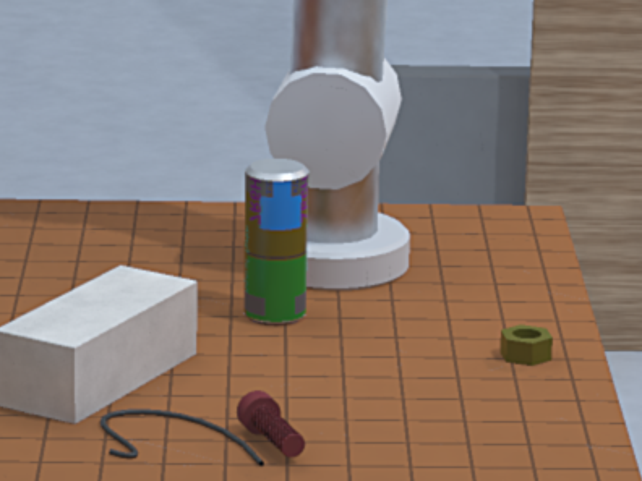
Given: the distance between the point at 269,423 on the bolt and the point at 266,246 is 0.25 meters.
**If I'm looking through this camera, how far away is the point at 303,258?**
2.31 meters.

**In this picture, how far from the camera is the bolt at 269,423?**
2.08 meters.

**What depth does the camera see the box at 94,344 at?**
2.13 meters.

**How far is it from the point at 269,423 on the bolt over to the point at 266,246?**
0.25 meters.

